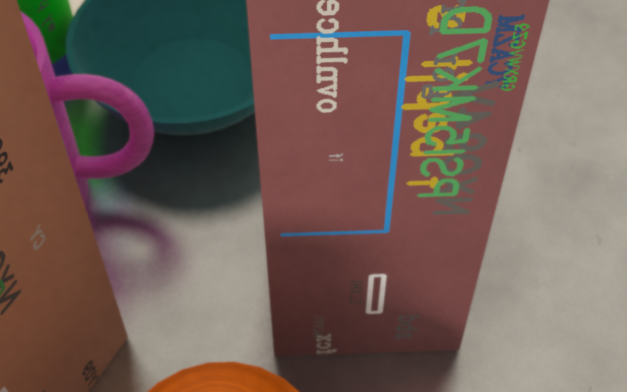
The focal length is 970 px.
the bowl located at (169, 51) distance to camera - 50 centimetres
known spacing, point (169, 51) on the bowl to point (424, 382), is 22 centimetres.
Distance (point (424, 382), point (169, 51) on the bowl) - 22 centimetres
